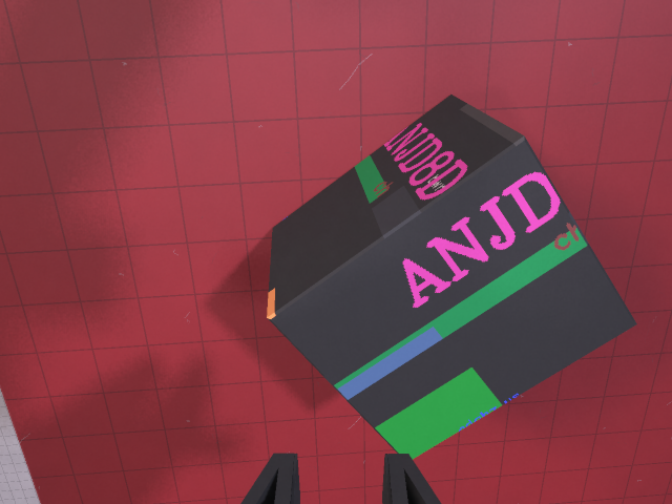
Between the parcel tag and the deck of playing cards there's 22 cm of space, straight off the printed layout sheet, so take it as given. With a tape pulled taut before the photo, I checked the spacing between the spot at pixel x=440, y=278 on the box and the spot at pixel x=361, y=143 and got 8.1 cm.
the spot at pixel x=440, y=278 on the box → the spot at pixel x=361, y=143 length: 8.1 cm
